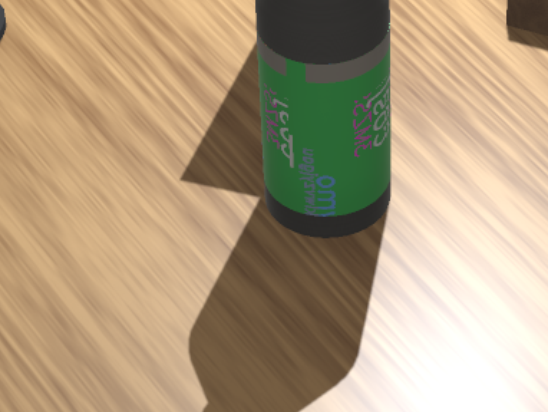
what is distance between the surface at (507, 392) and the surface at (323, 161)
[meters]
0.15 m
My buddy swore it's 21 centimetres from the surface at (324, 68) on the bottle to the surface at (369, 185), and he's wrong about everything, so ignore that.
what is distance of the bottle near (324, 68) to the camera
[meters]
1.21 m
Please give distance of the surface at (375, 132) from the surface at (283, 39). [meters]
0.08 m
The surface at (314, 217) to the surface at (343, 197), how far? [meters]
0.02 m
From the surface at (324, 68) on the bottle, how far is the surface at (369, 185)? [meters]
0.09 m
